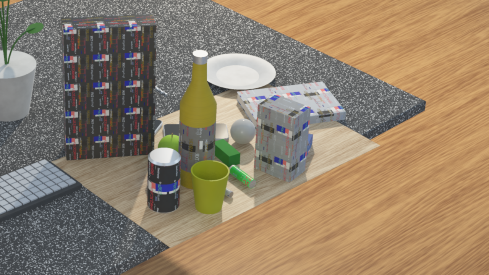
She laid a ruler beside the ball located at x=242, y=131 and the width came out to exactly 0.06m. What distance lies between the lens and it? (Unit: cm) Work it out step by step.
Real span ≈ 6.0 cm (from the question)
Edge pixels: (230, 131), (255, 131)
Span in pixels = 255 - 230 = 25 px
Focal length ≈ 1280 px
Depth = focal length × real span / span in pixels = 1280 × 6.0 / 25 = 307.2 cm
